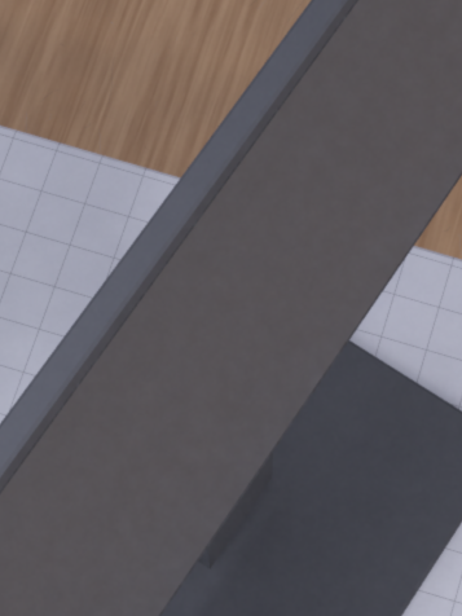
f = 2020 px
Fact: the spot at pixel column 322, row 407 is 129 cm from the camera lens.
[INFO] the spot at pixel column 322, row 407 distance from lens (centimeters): 129
